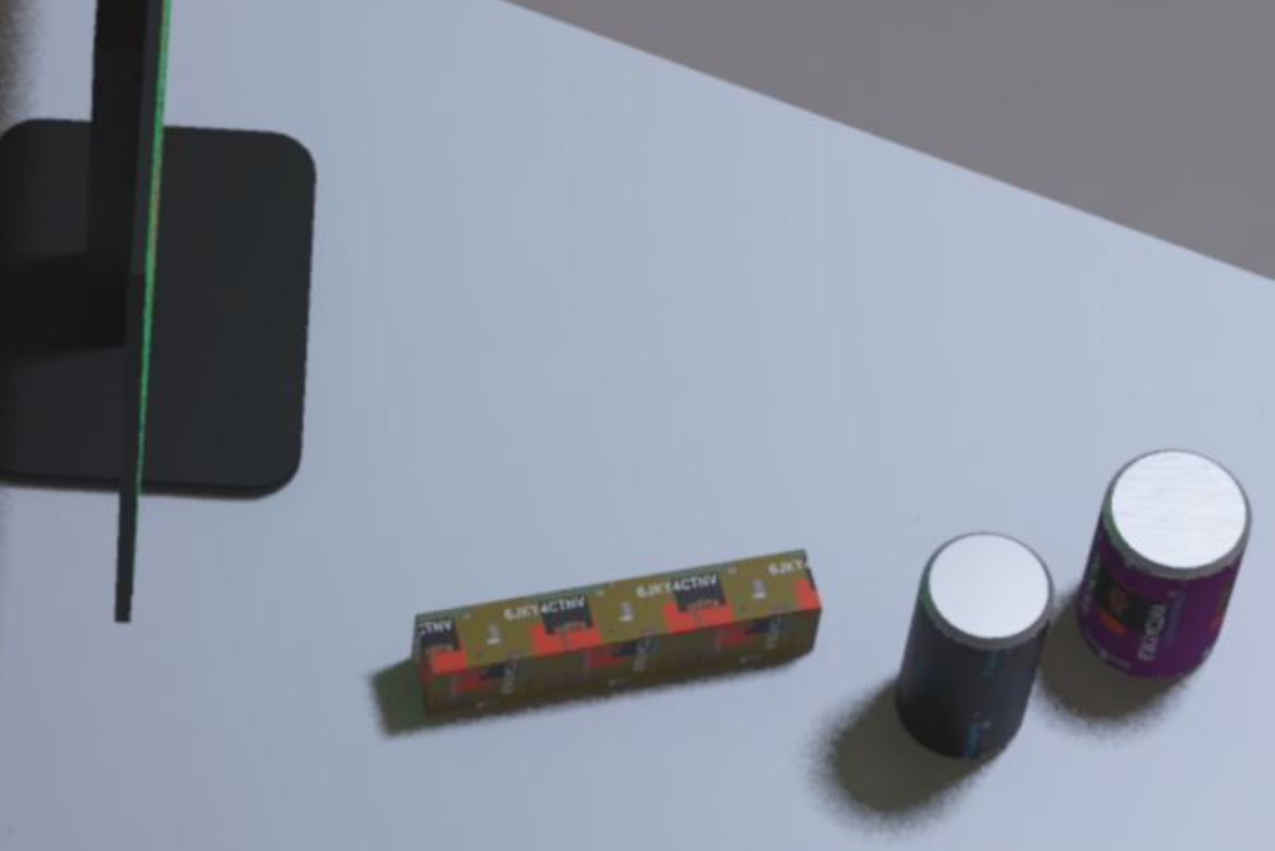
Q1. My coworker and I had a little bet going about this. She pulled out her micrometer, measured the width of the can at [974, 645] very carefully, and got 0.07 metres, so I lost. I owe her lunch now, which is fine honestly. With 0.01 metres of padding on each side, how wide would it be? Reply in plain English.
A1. That would be 0.09 metres.

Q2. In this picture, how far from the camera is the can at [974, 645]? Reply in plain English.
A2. The camera is 3.94 metres from the can at [974, 645].

